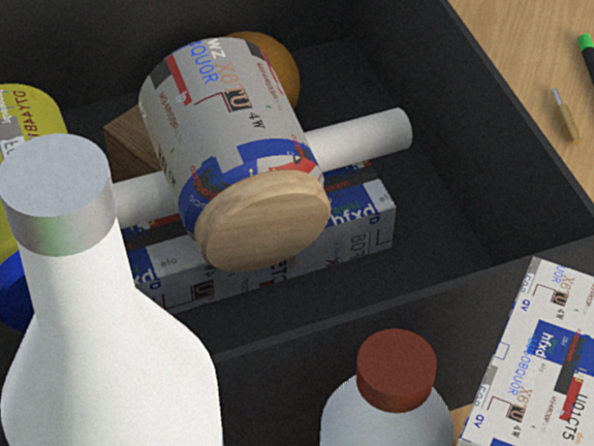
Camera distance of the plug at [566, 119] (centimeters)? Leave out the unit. 72
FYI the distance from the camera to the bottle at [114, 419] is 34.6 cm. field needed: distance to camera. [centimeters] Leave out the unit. 34.6
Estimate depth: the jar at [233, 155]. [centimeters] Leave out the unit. 54.4
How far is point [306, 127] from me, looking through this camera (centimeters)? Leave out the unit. 72.2
